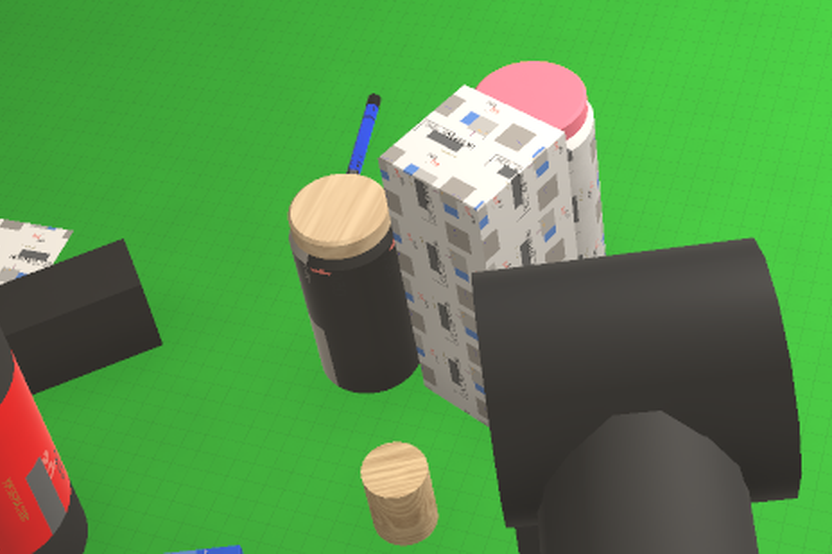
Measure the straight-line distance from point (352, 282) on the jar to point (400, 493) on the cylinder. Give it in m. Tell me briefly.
That's roughly 0.125 m.
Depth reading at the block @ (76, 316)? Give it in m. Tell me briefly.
That's 1.069 m.
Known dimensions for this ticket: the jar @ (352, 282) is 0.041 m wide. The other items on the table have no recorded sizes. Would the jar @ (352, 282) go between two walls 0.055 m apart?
Yes
